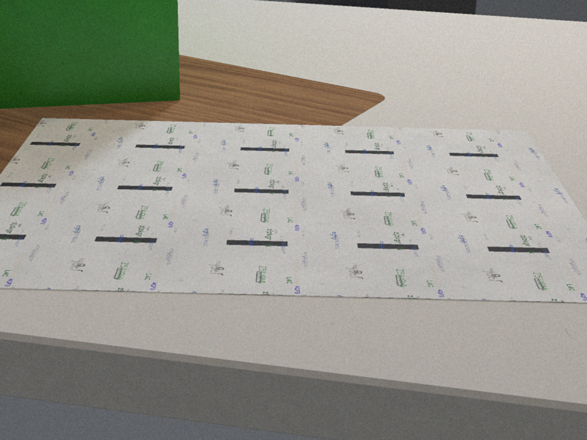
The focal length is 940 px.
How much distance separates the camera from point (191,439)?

165.2 centimetres

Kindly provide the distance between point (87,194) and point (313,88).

22.3 centimetres

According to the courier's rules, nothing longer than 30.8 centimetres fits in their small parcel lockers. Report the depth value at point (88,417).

170 centimetres

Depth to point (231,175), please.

50.1 centimetres

